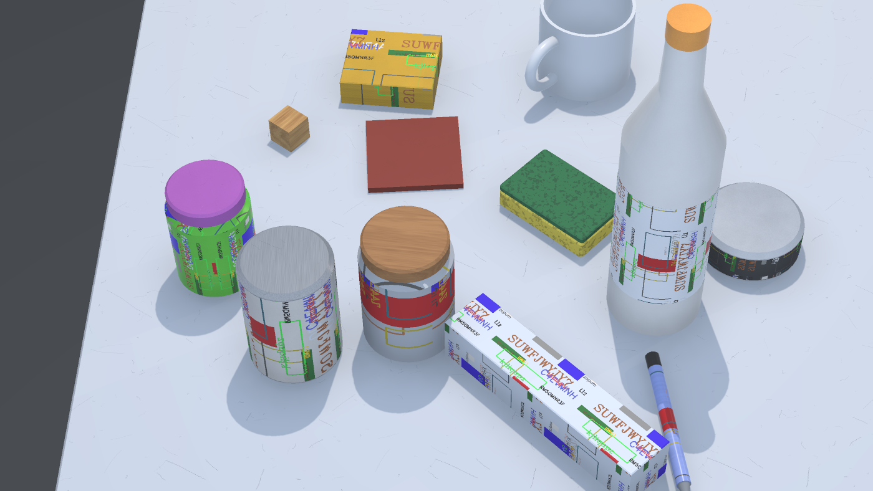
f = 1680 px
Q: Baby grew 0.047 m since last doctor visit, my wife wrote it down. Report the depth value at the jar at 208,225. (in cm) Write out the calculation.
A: True size ≈ 11.3 cm
Edges: (198, 161), (225, 295)
Size in pixels = √((225 − 198)² + (295 − 161)²) = 137 px
Distance = focal length × true size / size in pixels = 1680 × 11.3 / 137 = 138.6 cm
